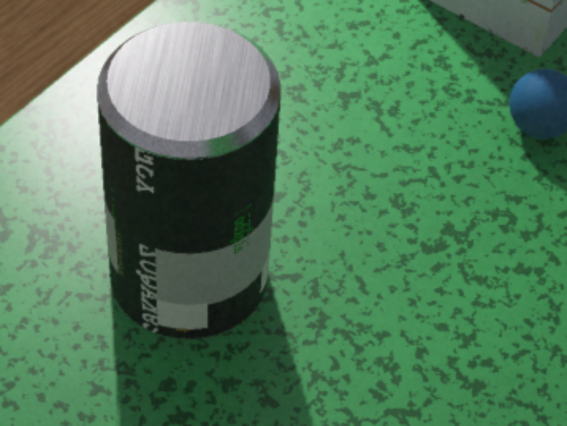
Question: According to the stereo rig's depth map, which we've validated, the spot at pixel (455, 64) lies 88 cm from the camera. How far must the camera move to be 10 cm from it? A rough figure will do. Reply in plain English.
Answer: Going by the figure you gave, it's 78 cm.

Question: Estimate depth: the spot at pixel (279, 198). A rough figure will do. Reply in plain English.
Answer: It's 81 cm away.

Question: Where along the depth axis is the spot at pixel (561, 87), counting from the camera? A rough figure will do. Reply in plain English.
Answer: 82 cm.

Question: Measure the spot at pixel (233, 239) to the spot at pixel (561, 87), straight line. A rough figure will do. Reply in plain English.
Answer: 23 cm

